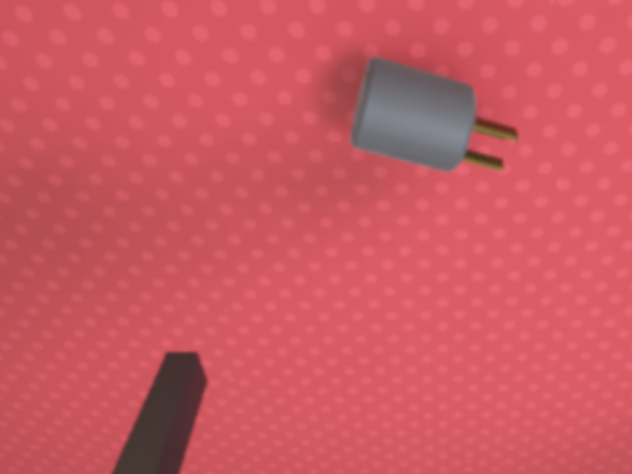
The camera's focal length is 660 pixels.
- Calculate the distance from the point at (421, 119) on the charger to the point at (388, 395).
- 18.7 cm
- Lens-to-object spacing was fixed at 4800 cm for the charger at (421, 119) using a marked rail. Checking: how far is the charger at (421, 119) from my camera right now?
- That 4800 cm doesn't fit this picture. I'd estimate 21.2 cm.
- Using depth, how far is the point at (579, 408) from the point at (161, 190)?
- 24.3 cm
